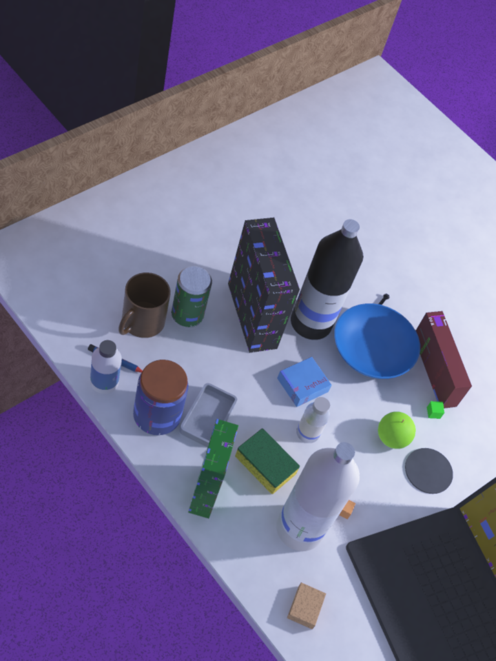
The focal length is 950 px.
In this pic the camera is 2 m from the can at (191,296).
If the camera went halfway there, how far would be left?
1 m
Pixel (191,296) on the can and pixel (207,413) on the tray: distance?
0.25 m
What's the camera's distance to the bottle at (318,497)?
1.66 m
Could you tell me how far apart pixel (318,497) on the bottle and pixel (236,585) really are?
0.28 m
